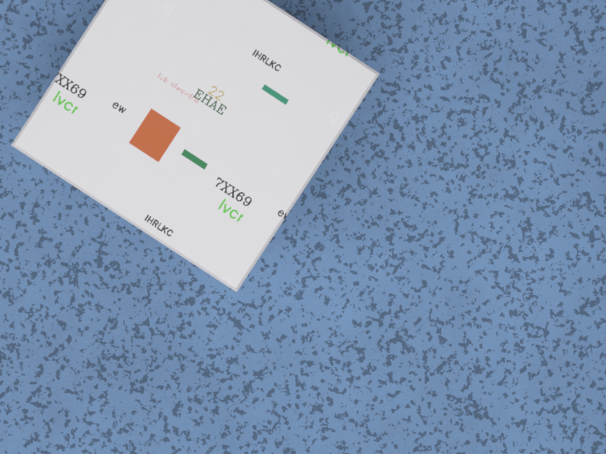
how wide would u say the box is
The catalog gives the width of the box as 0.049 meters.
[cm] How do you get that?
Real size: about 4.9 cm (given)
There's nothing to calculate: the width is 4.9 cm.
